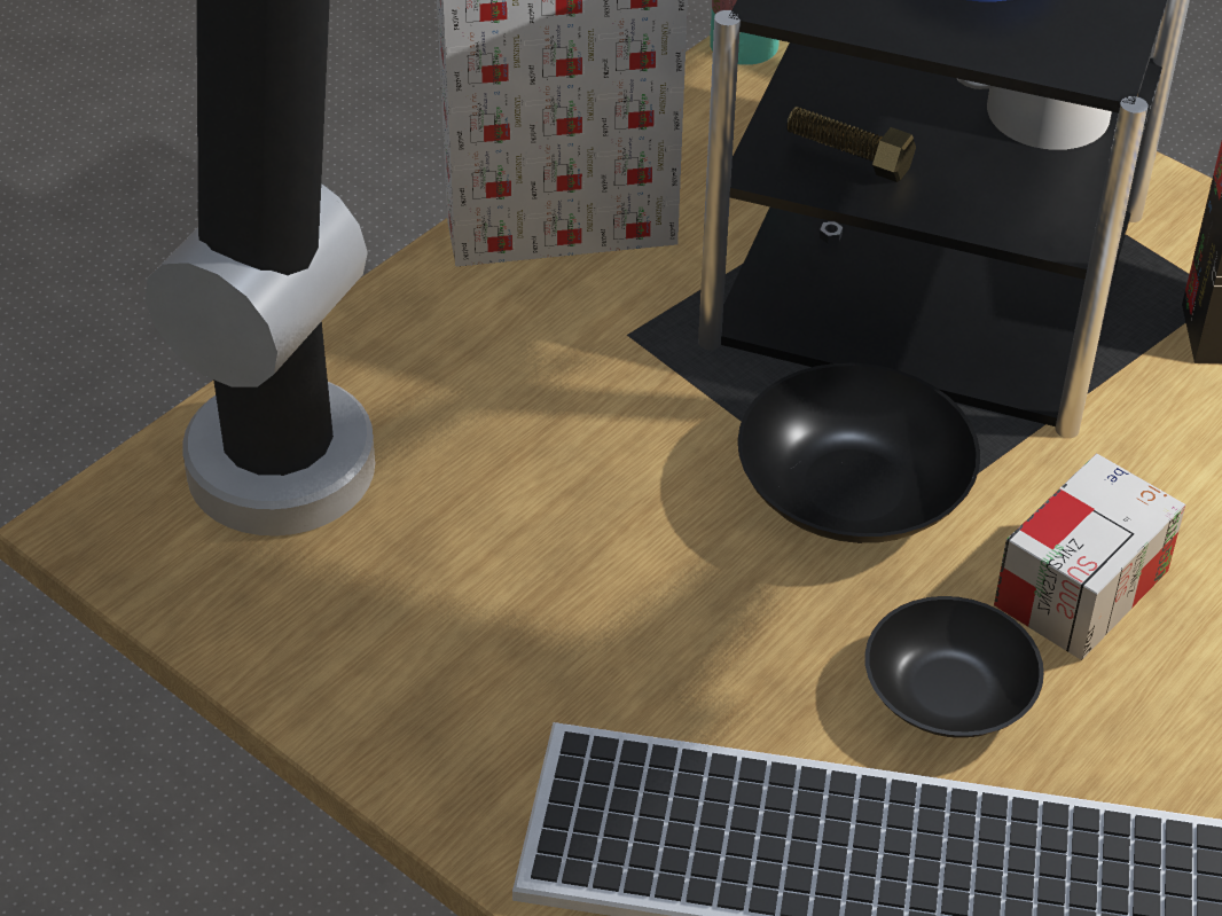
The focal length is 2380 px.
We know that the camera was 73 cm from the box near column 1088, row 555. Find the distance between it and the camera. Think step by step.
Depth = 73.0 cm (as stated)
There's nothing to calculate: the depth is 73.0 cm.
